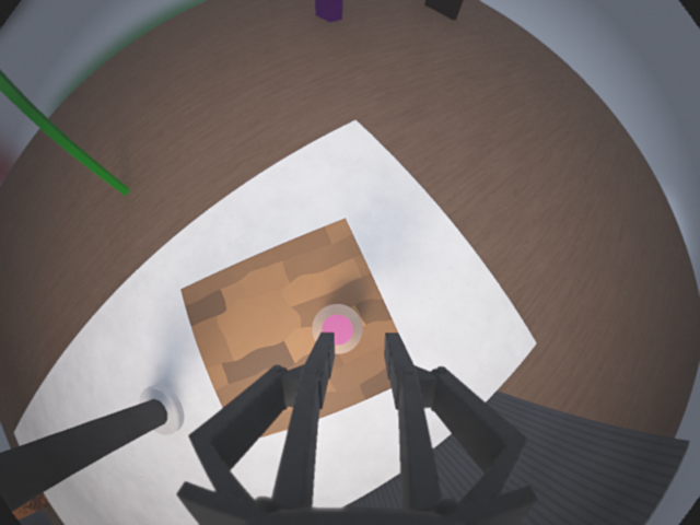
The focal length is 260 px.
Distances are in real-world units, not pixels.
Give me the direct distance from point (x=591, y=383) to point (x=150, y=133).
347.8 cm.
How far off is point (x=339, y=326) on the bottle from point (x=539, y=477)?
53.3 cm.
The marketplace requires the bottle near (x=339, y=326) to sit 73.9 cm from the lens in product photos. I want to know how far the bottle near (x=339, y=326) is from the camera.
24.8 cm.
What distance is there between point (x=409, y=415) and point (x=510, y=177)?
170.5 cm.
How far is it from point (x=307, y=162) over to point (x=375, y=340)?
32 cm.
